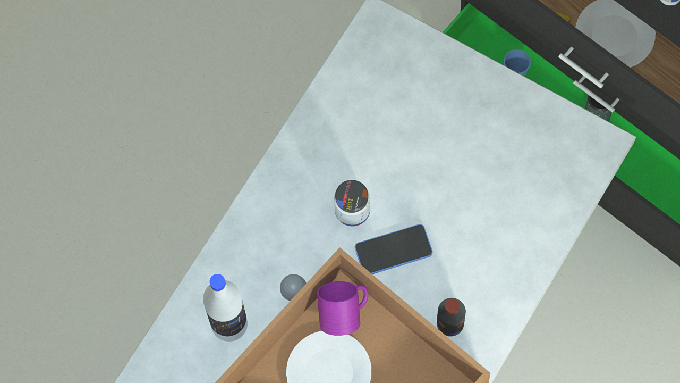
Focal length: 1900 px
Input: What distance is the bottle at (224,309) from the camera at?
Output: 3.74 m.
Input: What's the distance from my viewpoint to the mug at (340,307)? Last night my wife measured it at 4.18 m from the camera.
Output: 4.18 m.
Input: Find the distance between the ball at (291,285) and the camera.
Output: 4.26 m.
